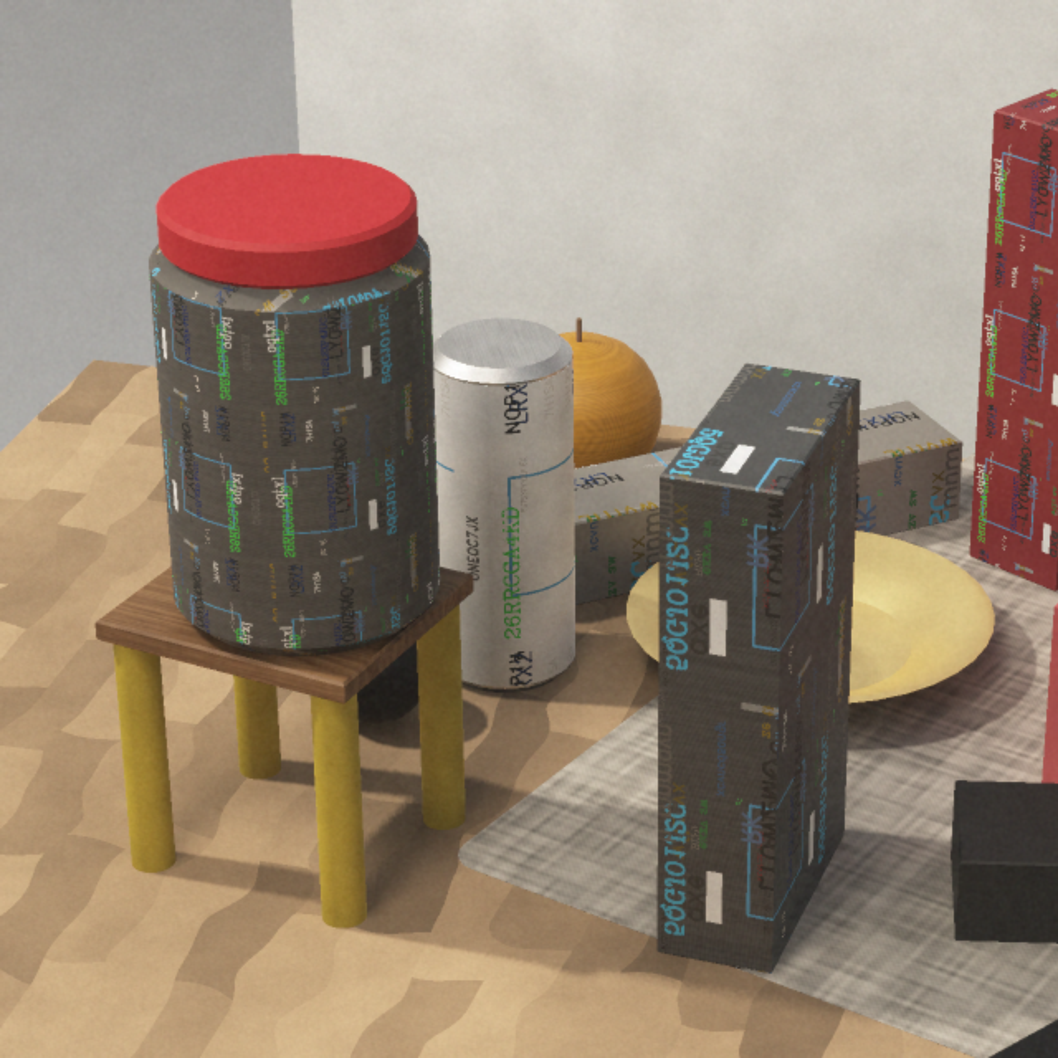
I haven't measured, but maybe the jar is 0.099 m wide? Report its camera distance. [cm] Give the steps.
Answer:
True size ≈ 8.5 cm
Edge pixels: (161, 414), (433, 395)
Apparent size = sqrt((433 - 161)^2 + (414 - 395)^2) = 273 px
Focal length ≈ 3170 px
Distance = focal length * true size / apparent size = 3170 * 8.5 / 273 = 98.7 cm
